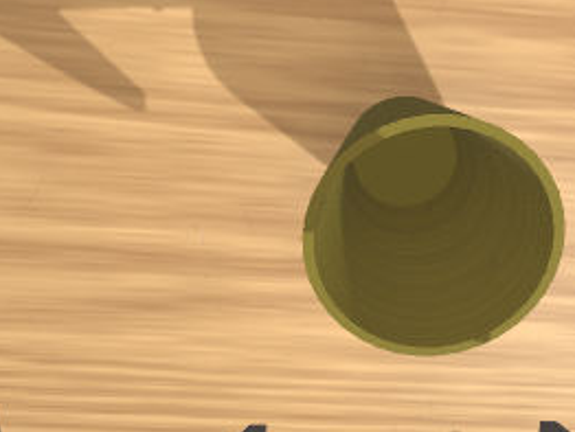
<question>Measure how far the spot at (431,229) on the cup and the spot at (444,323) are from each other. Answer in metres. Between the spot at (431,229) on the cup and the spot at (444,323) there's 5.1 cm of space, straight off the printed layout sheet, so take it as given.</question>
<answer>0.051 m.</answer>
